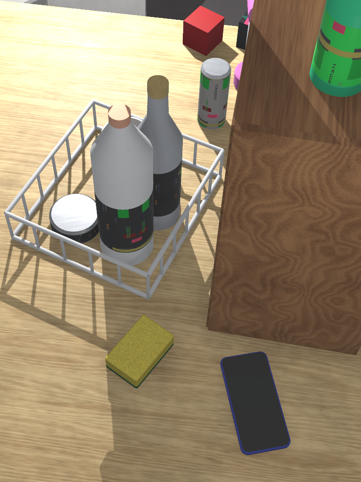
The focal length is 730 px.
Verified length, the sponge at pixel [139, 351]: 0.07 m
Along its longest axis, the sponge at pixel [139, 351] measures 0.07 m.
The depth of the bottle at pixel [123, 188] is 0.74 m.
